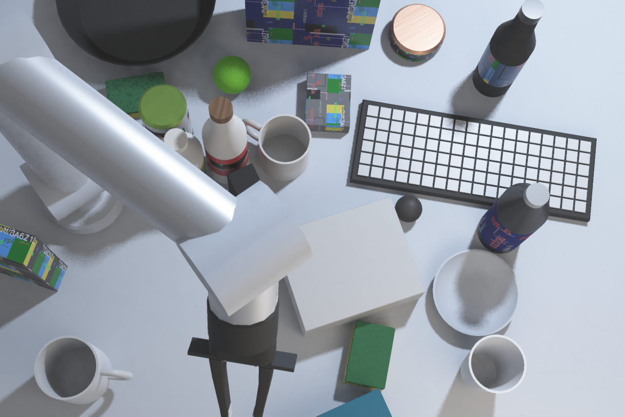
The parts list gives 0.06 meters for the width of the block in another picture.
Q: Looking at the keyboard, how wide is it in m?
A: 0.13
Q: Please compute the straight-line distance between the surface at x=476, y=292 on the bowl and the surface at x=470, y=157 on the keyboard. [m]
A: 0.2
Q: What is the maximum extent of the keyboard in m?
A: 0.36
